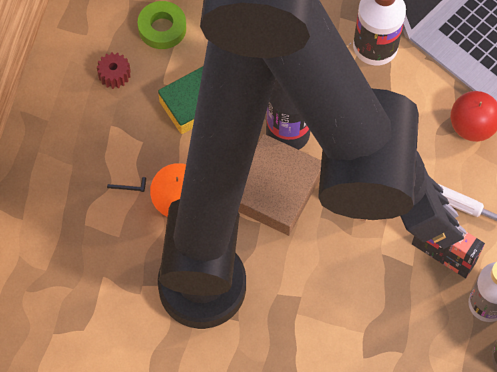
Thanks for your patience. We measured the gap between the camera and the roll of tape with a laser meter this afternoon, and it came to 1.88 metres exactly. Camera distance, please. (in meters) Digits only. 1.88
